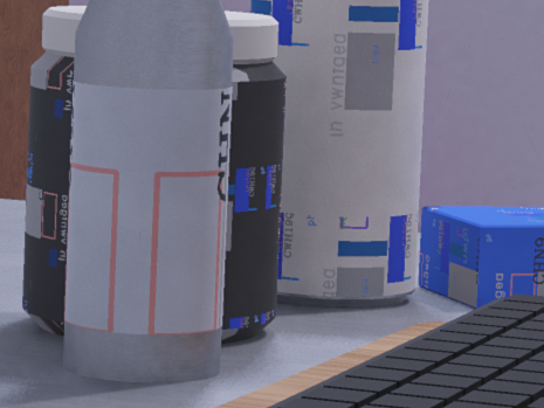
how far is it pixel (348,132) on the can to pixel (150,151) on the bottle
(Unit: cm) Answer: approximately 18 centimeters
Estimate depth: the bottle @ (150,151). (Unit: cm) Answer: approximately 88 centimeters
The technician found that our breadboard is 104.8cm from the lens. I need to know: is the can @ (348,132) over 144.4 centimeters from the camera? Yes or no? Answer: no
